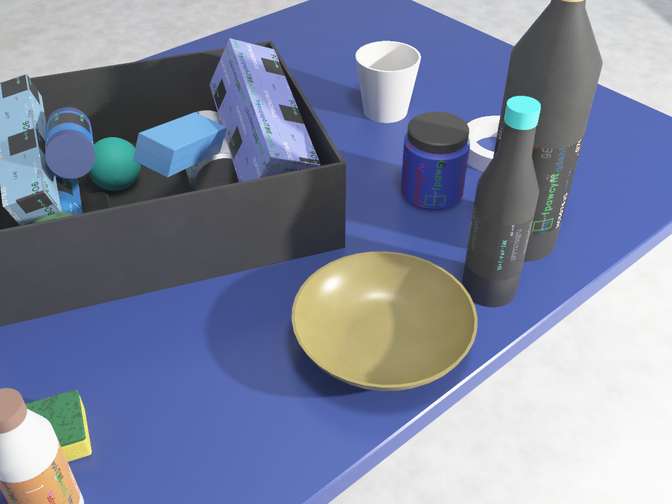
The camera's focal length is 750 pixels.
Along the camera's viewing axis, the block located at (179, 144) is 31.1 in out.
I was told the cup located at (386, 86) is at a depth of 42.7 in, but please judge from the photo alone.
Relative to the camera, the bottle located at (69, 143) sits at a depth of 30.7 in.
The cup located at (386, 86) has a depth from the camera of 40.4 in.
